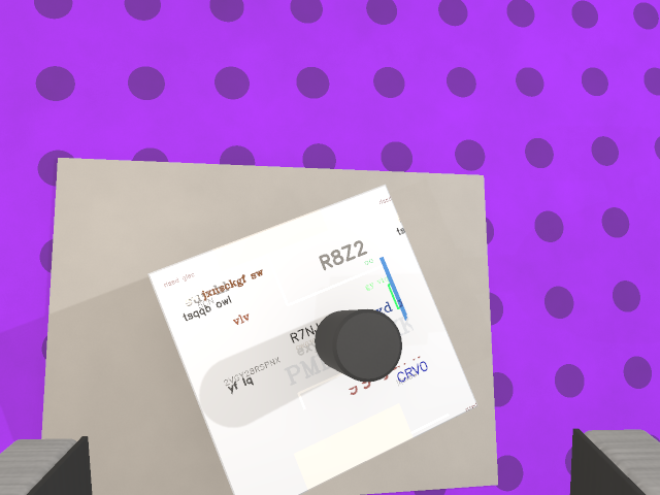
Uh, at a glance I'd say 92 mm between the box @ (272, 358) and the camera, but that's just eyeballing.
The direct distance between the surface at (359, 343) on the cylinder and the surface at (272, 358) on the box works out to 60 mm.
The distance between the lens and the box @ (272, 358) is 258 mm.
